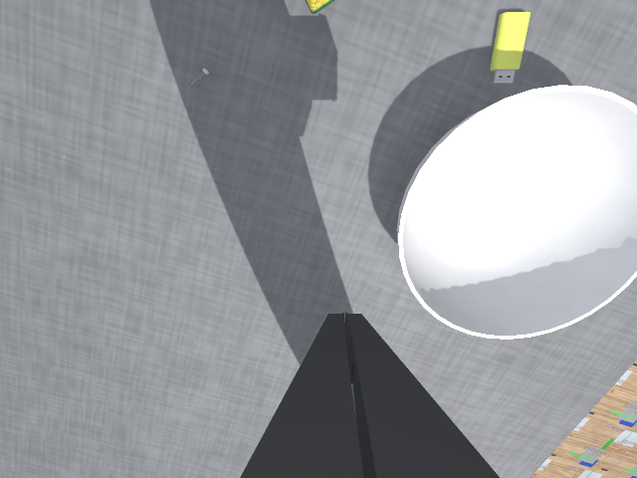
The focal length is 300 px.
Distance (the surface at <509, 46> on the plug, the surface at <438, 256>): 17 centimeters.
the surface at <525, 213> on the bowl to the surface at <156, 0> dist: 35 centimeters.
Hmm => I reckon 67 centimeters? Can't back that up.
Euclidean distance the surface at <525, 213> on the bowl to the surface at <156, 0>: 35 centimeters.
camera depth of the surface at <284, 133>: 25 centimeters.
